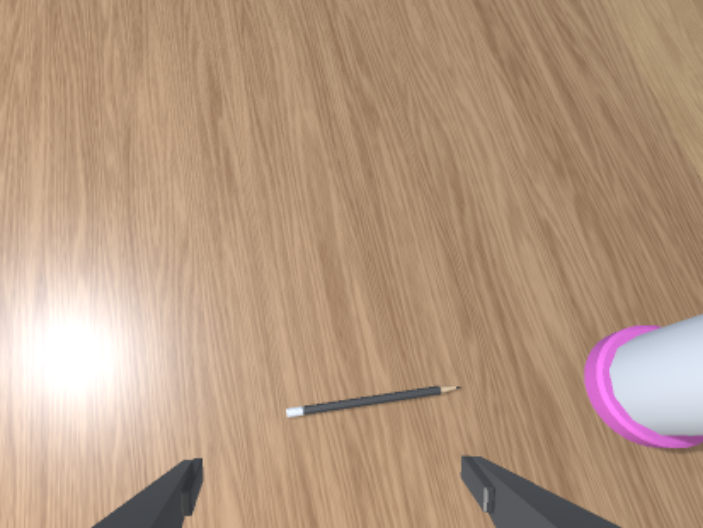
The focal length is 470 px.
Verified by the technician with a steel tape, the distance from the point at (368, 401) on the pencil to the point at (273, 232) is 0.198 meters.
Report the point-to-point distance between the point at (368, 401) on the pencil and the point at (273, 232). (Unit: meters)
0.198
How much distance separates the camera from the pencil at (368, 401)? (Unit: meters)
0.428
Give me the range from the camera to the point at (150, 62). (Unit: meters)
0.567
